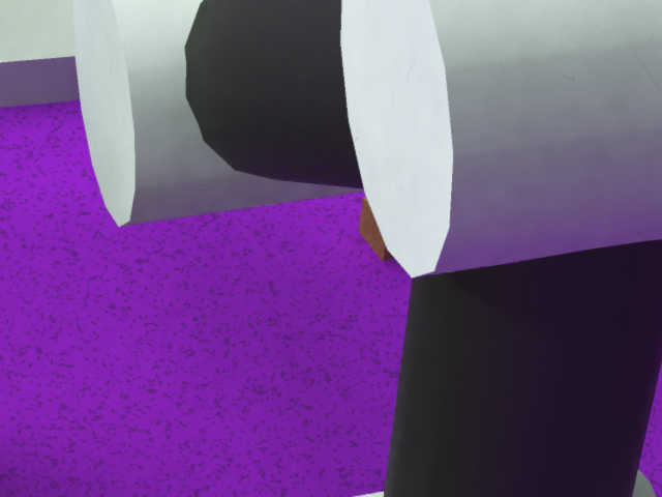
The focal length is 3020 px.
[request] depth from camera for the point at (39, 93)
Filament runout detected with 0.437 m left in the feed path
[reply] The z-distance from the camera to the point at (39, 93) is 1.336 m.
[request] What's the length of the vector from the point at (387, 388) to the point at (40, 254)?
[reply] Straight-line distance, the point at (387, 388) to the point at (40, 254): 0.16 m.
